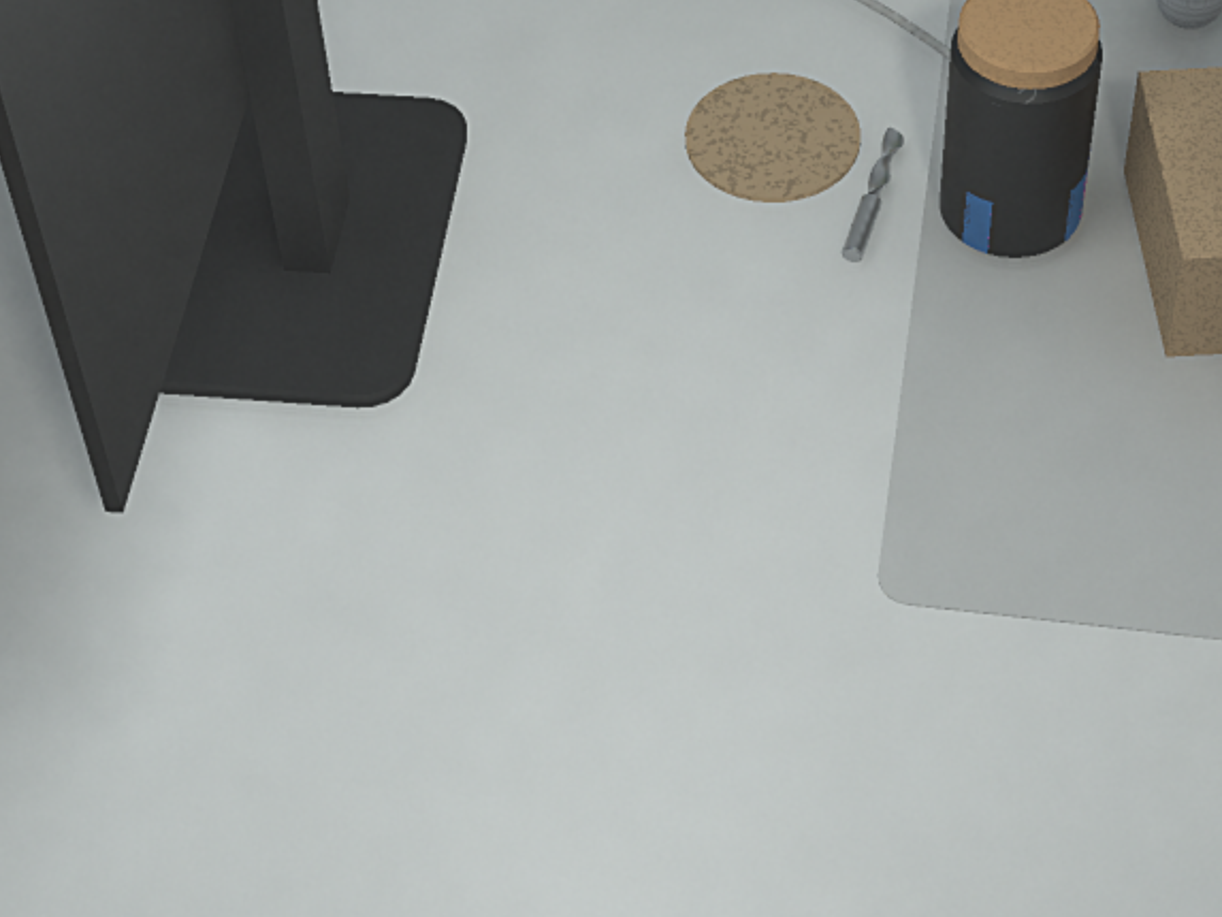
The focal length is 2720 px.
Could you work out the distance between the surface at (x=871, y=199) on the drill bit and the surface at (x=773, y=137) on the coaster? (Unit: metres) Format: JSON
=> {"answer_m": 0.08}
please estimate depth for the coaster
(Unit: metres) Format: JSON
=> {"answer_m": 1.5}
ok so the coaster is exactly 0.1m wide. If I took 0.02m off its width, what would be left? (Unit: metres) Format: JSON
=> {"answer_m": 0.08}
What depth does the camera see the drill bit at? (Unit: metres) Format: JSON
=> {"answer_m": 1.51}
